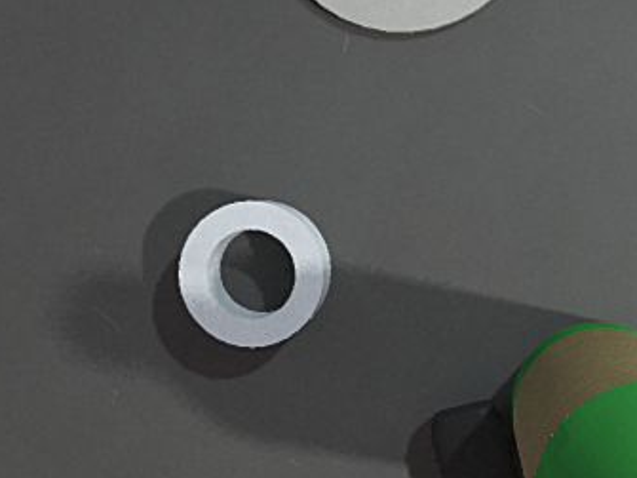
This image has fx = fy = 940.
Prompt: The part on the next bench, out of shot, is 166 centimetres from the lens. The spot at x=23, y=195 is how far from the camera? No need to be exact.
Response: The camera is 36 centimetres from the spot at x=23, y=195.

